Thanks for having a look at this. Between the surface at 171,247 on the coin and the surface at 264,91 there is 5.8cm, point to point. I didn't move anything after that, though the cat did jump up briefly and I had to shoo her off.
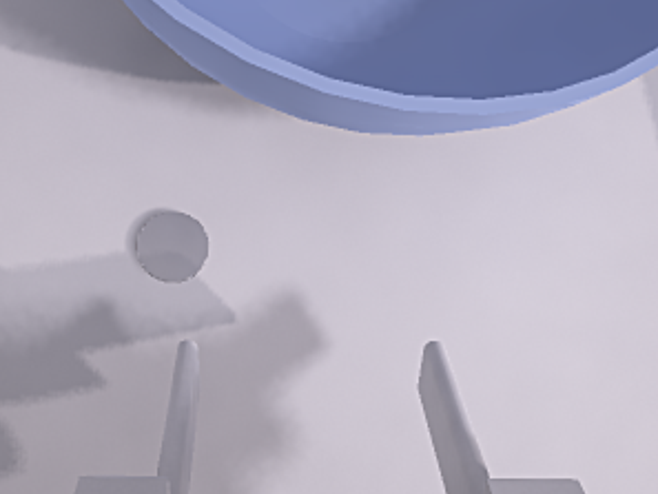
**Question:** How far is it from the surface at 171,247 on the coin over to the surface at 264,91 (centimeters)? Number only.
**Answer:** 5.8

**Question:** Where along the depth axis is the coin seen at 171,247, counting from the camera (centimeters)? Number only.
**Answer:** 16

